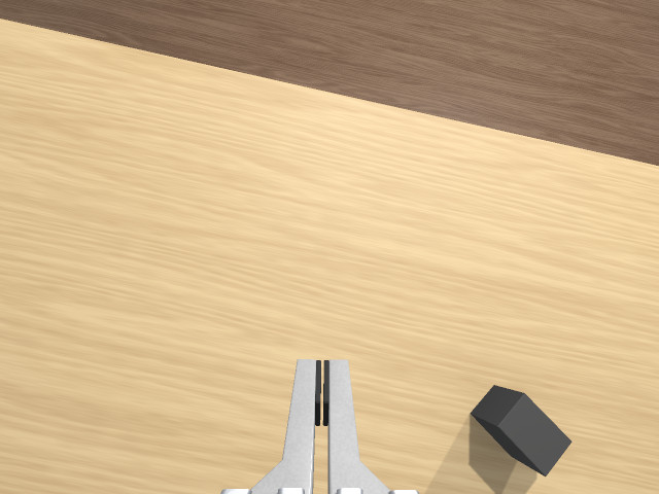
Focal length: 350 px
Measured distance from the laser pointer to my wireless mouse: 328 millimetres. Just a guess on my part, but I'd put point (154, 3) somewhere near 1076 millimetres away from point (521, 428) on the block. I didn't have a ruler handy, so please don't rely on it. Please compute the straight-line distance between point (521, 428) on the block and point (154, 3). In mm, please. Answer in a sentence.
A straight line from point (521, 428) on the block to point (154, 3) would be 1430 millimetres long.

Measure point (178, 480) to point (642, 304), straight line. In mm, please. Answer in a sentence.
The straight-line distance between point (178, 480) and point (642, 304) is 302 millimetres.

